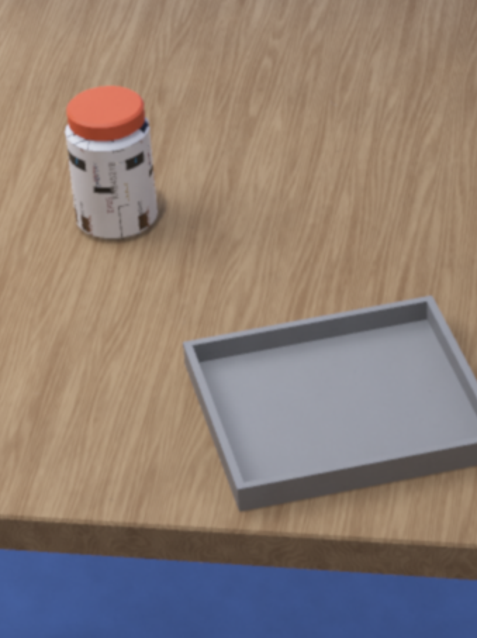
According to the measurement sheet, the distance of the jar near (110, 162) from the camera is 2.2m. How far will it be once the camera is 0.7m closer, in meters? 1.5m
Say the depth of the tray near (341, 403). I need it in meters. Roughly 2.04m
